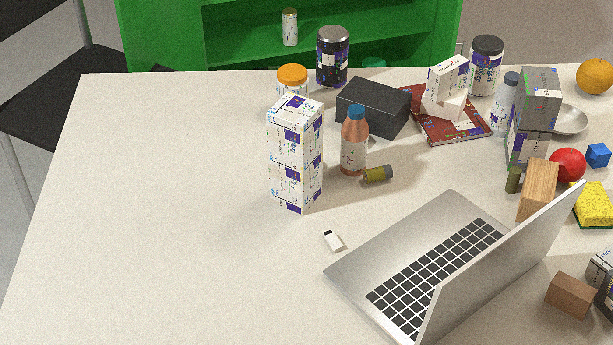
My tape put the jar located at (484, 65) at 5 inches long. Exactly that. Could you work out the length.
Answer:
5 inches
